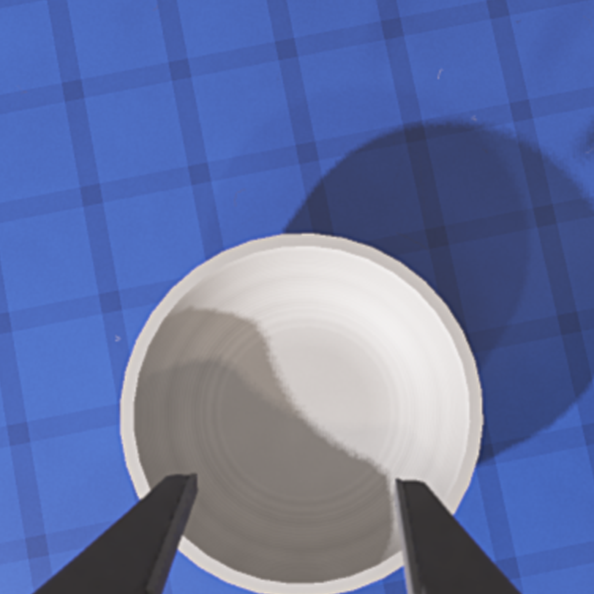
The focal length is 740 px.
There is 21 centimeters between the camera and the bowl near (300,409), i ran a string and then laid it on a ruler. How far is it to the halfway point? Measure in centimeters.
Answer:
That would be 10.5 centimetres.
